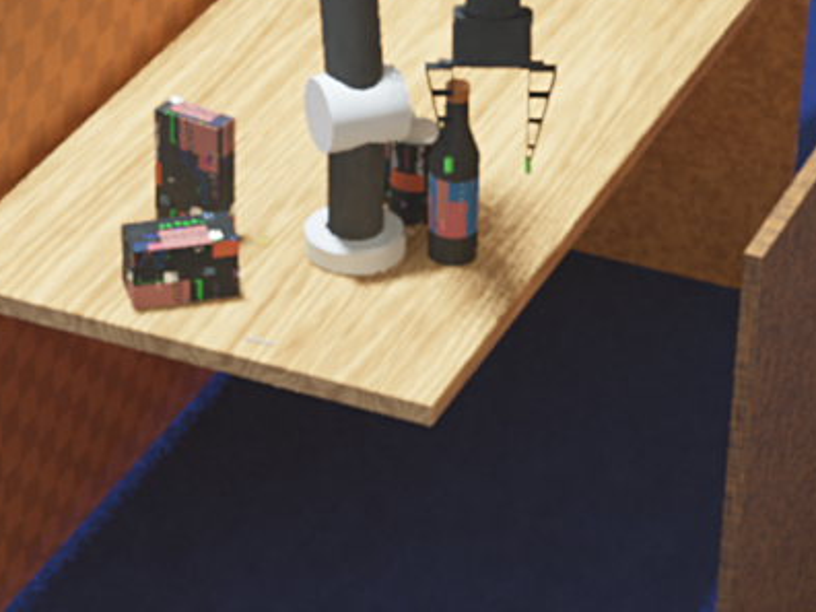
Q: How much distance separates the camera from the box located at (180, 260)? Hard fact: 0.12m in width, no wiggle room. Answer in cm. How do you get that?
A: True size = 12.0 cm (as stated)
Edge pixels: (122, 267), (237, 252)
Size in pixels = sqrt((237 - 122)^2 + (267 - 252)^2) = 116 px
Focal length: about 3510 px
Distance from the camera = focal length * true size / size in pixels = 3510 * 12.0 / 116 = 363.1 cm
